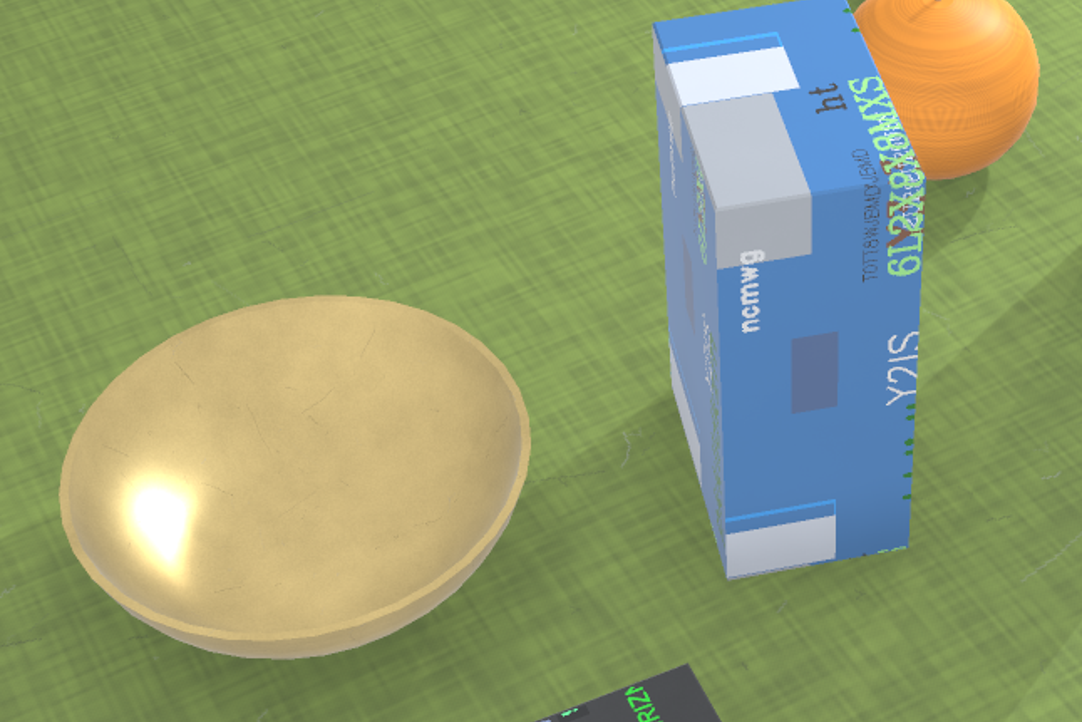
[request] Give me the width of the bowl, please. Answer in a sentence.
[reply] The bowl measures 15.3 centimetres across.
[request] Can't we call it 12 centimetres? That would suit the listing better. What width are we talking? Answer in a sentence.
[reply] The true width of the bowl is 15.3 centimetres.
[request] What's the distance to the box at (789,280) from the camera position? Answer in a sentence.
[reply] The camera is separated from the box at (789,280) by 67.9 centimetres.
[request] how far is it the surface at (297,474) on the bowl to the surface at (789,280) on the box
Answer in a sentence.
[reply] Measured in 3D, the distance from the surface at (297,474) on the bowl to the surface at (789,280) on the box is 21.9 centimetres.
